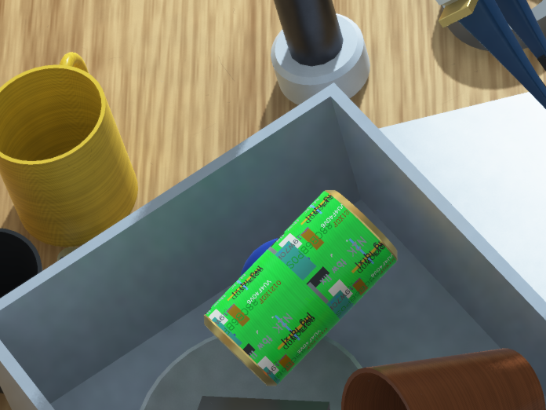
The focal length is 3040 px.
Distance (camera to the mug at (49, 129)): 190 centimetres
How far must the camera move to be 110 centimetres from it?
80 centimetres.
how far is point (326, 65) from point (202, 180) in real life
Around 17 centimetres.
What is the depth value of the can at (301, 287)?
Around 166 centimetres.
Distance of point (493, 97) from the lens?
Around 188 centimetres.
